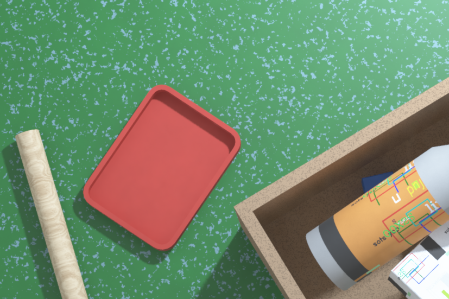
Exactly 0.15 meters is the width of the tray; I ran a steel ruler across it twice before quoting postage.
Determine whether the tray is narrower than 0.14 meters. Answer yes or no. No
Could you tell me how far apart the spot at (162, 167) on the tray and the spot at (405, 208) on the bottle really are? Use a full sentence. The 3D distance between the spot at (162, 167) on the tray and the spot at (405, 208) on the bottle comes to 0.42 meters.
